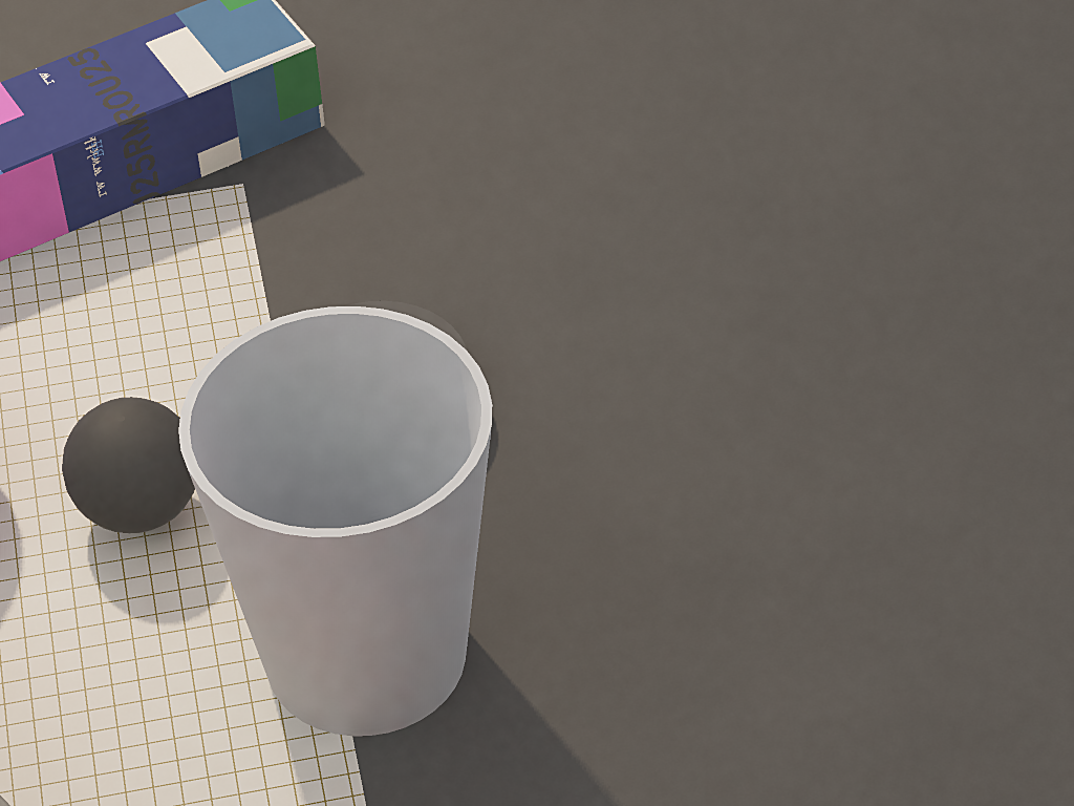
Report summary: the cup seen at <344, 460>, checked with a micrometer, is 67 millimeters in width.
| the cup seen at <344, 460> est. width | 67 millimeters |
